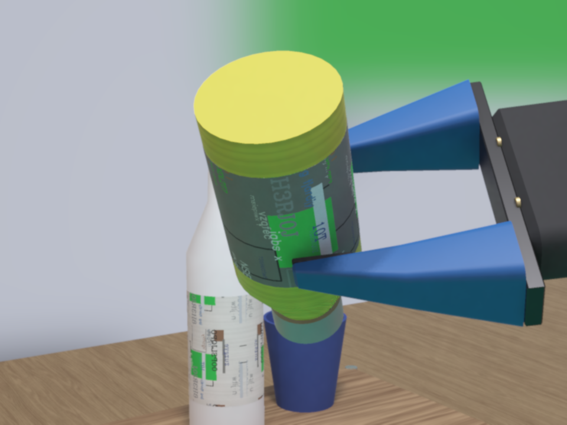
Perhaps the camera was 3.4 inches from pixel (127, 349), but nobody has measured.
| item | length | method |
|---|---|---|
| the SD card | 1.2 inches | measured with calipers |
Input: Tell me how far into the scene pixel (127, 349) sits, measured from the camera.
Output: 173.2 inches
